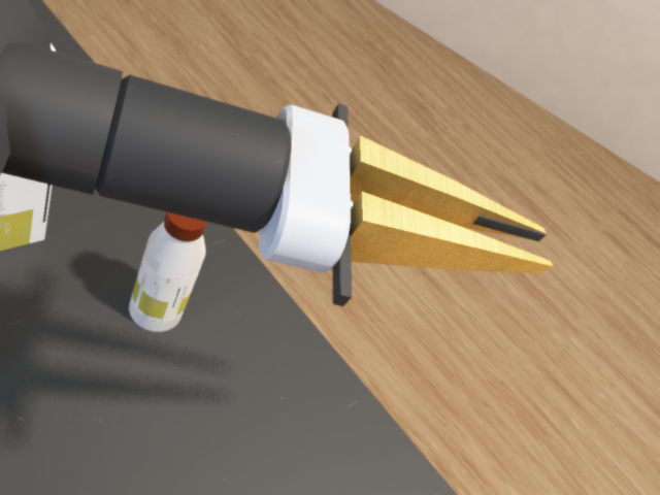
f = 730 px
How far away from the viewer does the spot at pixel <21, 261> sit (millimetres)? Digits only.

593

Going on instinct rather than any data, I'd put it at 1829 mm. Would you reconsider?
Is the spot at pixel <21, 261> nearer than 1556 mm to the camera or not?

yep

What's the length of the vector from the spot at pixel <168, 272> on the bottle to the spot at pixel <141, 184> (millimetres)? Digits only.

240

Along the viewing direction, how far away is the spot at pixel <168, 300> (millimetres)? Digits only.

567

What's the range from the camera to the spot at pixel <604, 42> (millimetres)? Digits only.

2382

